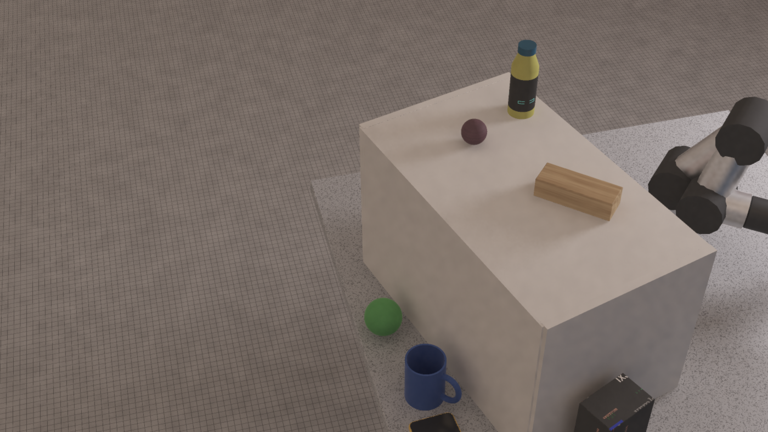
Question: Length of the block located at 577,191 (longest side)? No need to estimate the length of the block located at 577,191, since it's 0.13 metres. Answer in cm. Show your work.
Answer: Physical size ≈ 13.0 cm (given)
Answer: 13.0 cm
